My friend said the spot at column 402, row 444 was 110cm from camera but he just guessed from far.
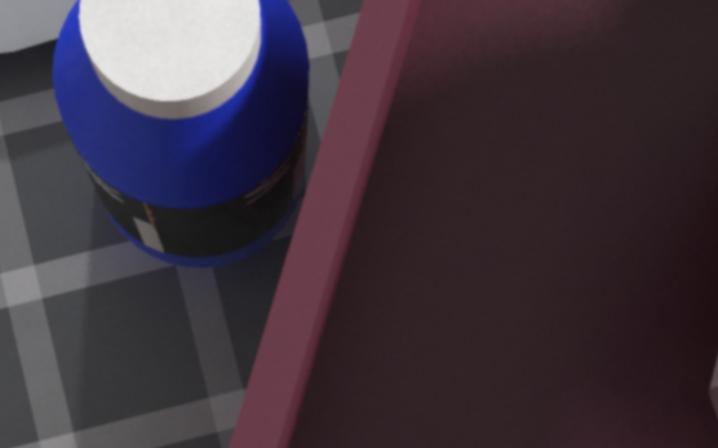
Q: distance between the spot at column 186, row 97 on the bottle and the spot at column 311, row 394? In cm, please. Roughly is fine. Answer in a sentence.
It's about 13cm.

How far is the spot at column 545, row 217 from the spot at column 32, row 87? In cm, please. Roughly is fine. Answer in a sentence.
The distance is about 12cm.

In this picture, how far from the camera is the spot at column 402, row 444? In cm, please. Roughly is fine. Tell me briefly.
43cm, roughly.

